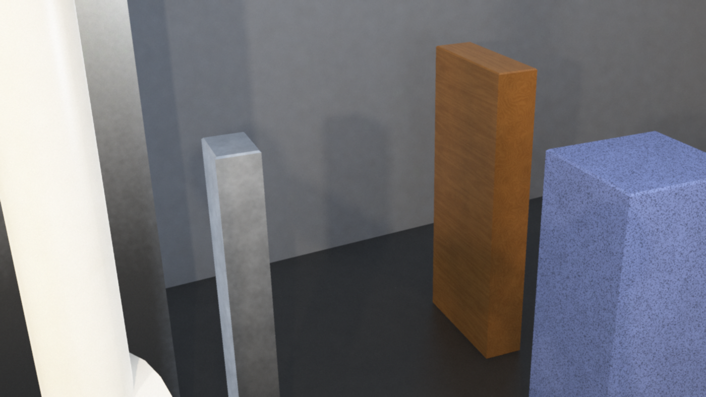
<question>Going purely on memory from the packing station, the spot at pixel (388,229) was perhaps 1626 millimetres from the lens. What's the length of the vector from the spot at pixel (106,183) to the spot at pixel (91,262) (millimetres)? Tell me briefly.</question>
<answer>1296 millimetres</answer>
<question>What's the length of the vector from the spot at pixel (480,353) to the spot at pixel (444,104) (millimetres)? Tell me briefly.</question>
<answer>Somewhere around 814 millimetres.</answer>
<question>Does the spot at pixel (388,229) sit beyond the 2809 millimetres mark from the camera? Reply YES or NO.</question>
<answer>YES.</answer>
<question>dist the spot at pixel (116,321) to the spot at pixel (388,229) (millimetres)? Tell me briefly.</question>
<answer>I'd say 2910 millimetres.</answer>
